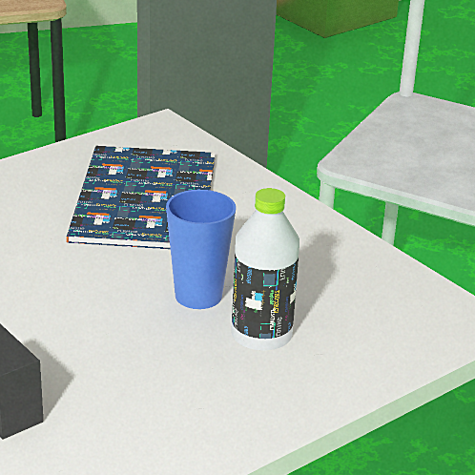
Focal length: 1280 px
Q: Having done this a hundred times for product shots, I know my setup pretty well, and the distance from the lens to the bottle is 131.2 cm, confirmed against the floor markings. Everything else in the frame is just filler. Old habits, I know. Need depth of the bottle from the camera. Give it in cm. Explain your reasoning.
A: Distance ≈ 131.2 cm (given)
So the depth is 131.2 cm.
